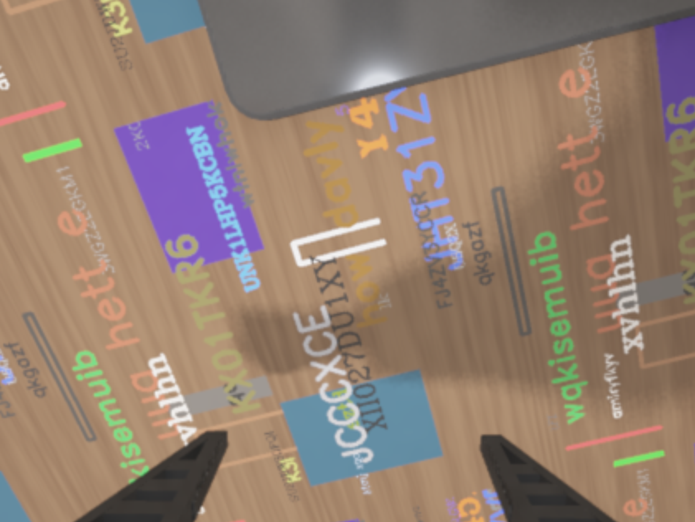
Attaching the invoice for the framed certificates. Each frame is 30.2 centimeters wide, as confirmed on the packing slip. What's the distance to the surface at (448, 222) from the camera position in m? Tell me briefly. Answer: The range from the camera to the surface at (448, 222) is 0.133m.
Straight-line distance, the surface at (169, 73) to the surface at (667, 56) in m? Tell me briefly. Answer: Measured point to point, the surface at (169, 73) and the surface at (667, 56) are 0.142m apart.
